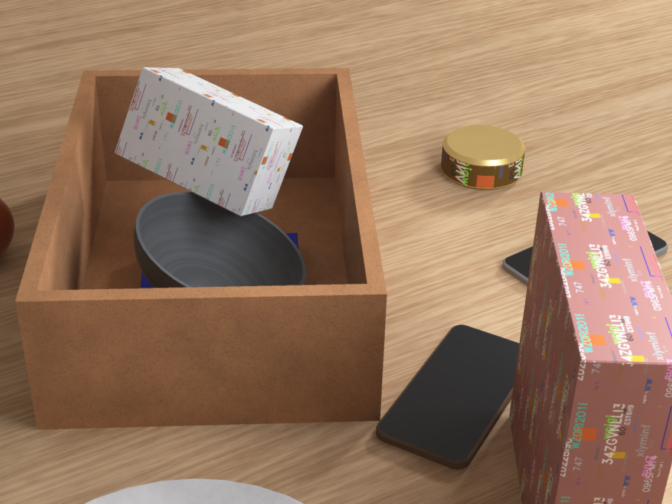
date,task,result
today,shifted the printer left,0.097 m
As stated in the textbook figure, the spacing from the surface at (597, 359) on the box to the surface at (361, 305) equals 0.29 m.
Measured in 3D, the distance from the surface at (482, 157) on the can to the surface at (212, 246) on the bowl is 0.408 m.
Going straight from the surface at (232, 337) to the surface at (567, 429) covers 0.345 m.
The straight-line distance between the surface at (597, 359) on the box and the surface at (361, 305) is 0.29 m.
